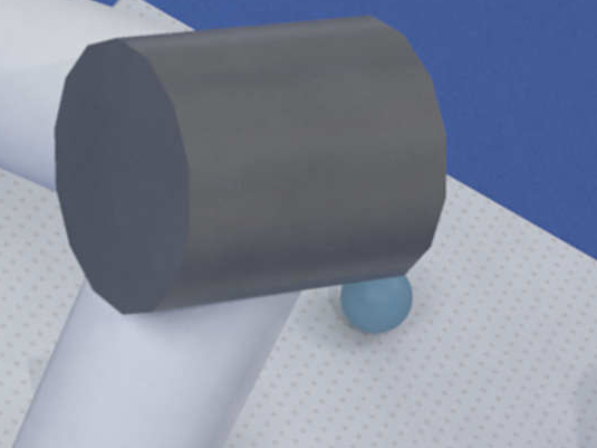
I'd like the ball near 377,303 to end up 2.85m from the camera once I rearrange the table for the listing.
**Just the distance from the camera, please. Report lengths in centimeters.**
162.5cm from the camera.

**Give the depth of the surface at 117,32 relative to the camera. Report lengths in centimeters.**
It's 96.4cm away.

